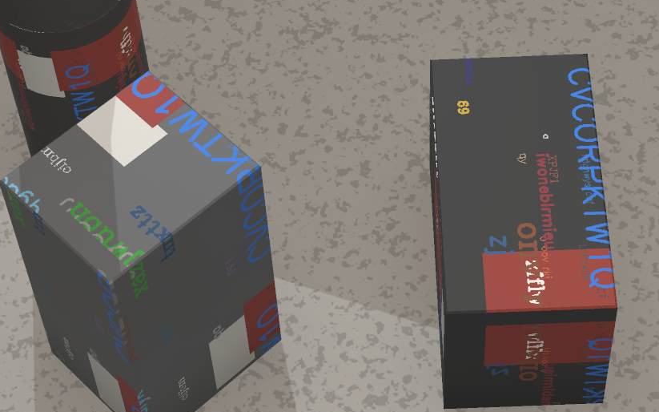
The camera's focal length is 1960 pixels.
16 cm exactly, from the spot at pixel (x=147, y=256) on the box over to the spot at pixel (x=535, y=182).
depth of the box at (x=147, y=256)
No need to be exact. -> 68 cm.
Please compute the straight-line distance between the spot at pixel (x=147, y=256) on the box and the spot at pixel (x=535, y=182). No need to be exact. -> 16 cm.
